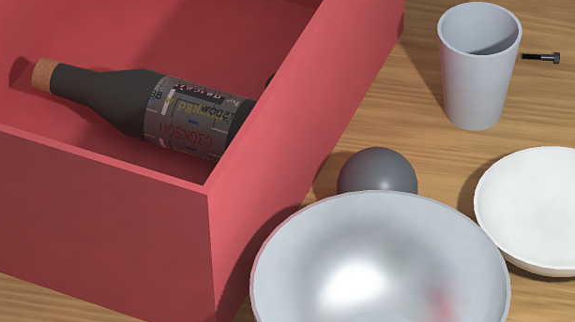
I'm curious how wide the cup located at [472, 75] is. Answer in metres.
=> 0.06 m
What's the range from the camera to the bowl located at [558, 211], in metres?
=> 1.48 m
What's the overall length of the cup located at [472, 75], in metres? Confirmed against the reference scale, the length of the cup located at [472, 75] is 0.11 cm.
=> About 0.11 m, going by the photo. Is 0.11 cm a typo?
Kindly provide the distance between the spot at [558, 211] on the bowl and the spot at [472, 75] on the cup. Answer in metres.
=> 0.13 m
